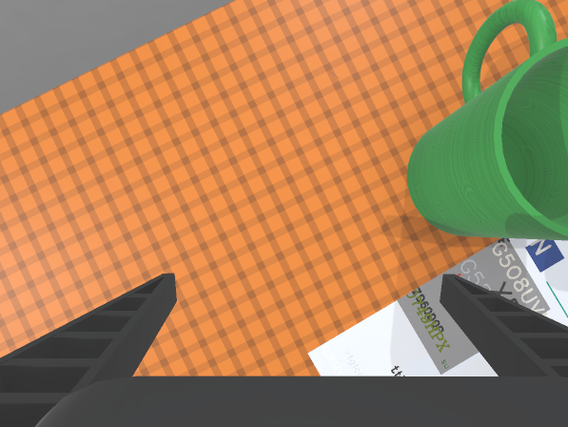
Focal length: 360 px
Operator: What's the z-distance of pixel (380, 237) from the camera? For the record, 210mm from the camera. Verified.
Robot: 210mm
